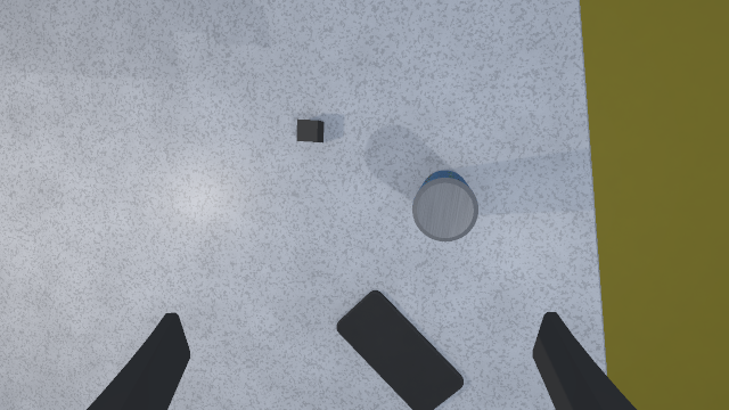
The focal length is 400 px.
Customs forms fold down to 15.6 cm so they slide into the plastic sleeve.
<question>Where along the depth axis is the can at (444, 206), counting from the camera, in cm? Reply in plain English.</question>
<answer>The can at (444, 206) has a depth from the camera of 31.8 cm.</answer>
